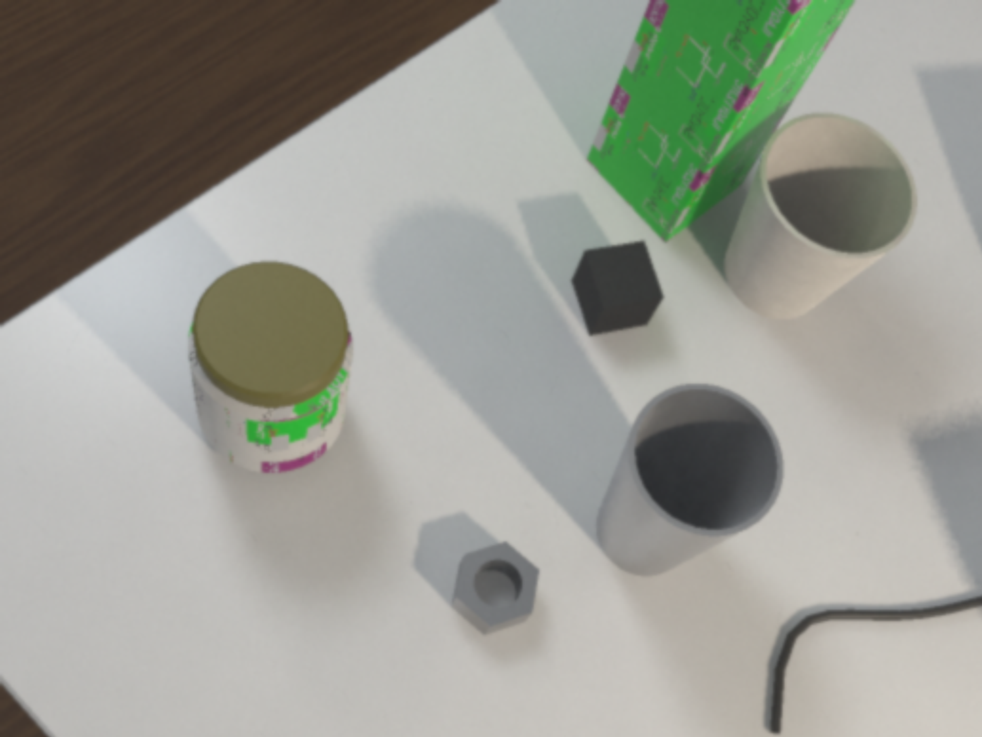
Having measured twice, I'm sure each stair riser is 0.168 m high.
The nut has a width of 0.043 m.
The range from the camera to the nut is 0.647 m.
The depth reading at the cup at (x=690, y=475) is 0.667 m.
